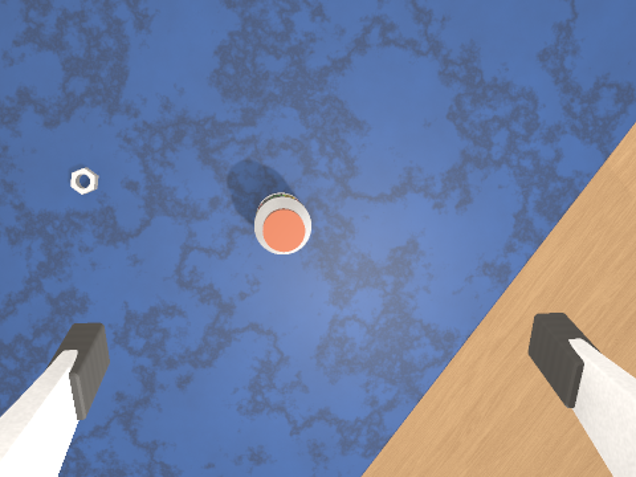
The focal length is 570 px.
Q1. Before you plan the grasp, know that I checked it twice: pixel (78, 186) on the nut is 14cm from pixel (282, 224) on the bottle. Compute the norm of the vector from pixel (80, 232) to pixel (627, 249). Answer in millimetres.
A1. Around 823 mm

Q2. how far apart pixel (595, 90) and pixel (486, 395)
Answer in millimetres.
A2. Around 643 mm

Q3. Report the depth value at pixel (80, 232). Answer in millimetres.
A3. Around 354 mm

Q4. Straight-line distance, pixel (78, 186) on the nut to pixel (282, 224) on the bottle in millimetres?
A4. 140 mm

